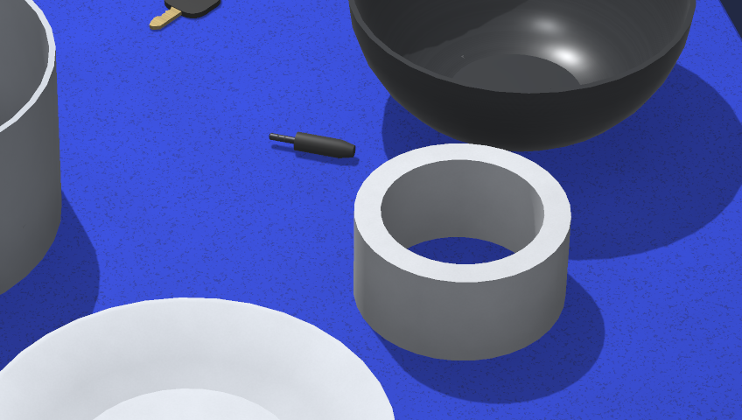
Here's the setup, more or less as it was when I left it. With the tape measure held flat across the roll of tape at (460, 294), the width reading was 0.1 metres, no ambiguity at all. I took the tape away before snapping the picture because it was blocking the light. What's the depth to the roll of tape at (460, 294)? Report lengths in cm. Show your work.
Real span: about 10.0 cm (from the question)
Edges: (353, 249), (567, 254)
Span in the image = sqrt((567 - 353)^2 + (254 - 249)^2) = 214 px
Focal length: about 2910 px
Distance from the camera = focal length * real span / span in the image = 2910 * 10.0 / 214 = 136.0 cm
